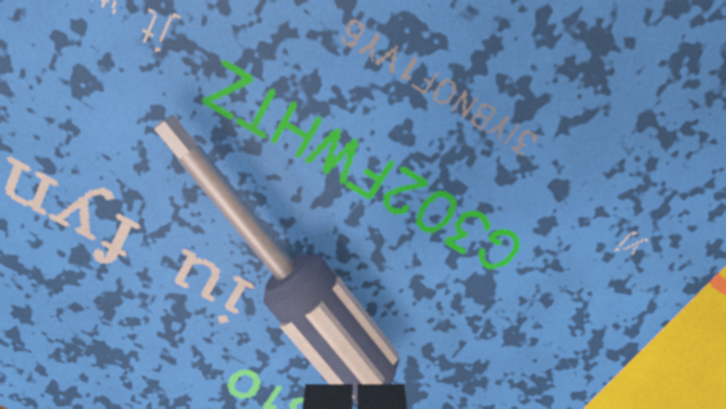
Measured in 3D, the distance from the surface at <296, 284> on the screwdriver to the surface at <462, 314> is 5.7 centimetres.
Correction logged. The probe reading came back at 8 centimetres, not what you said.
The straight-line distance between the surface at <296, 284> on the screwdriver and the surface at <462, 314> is 8 centimetres.
